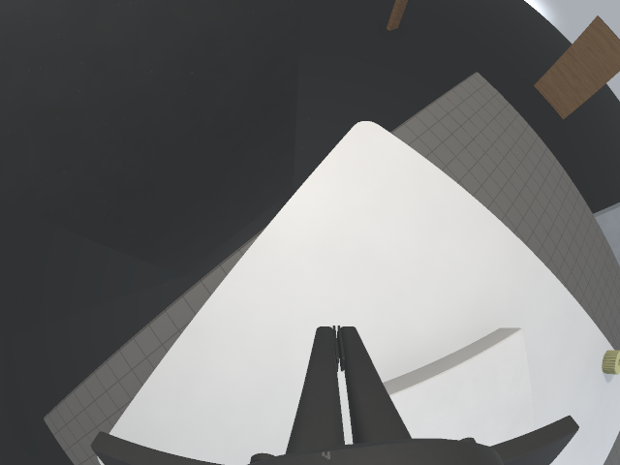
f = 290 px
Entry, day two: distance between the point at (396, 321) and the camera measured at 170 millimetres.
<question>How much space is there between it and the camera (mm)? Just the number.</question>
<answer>170</answer>
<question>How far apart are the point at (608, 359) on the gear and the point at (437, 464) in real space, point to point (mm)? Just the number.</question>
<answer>334</answer>
